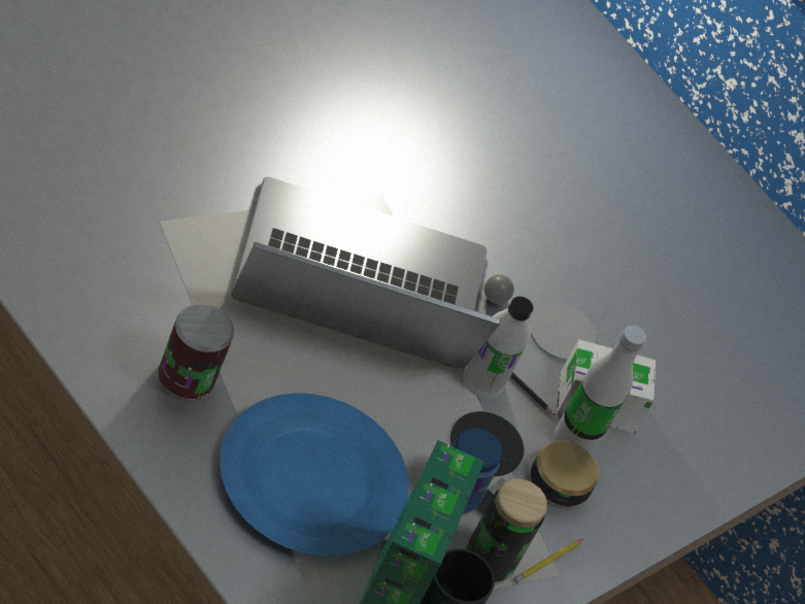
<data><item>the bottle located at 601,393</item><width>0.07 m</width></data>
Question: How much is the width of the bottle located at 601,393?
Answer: 0.07 m

